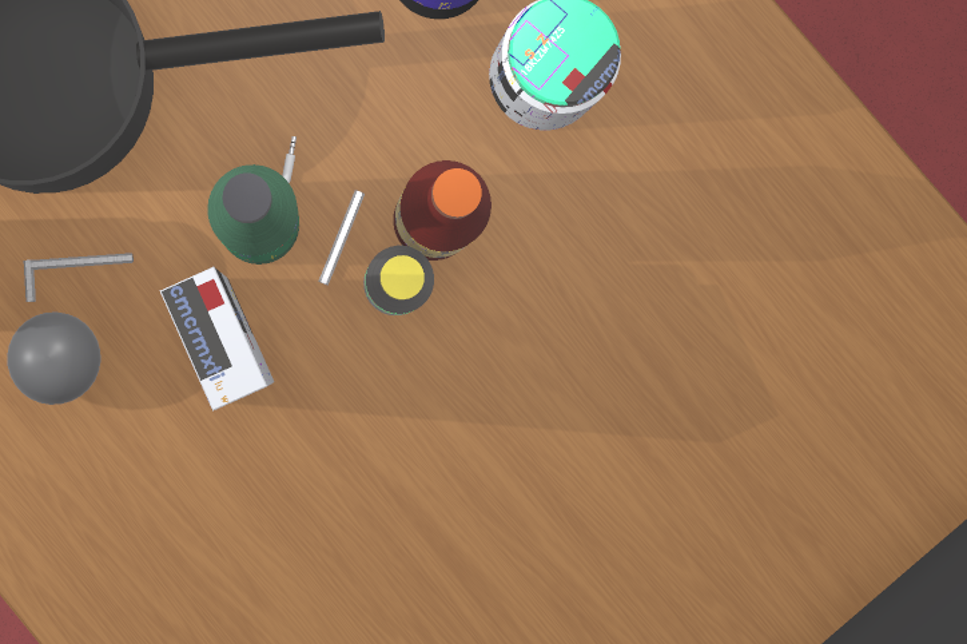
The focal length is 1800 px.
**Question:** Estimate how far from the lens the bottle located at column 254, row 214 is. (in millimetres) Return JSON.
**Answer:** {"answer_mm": 1108}

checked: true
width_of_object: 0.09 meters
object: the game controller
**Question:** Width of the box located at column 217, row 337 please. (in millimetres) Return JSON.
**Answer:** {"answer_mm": 43}

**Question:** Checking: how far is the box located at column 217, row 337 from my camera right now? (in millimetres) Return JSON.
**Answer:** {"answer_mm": 1148}

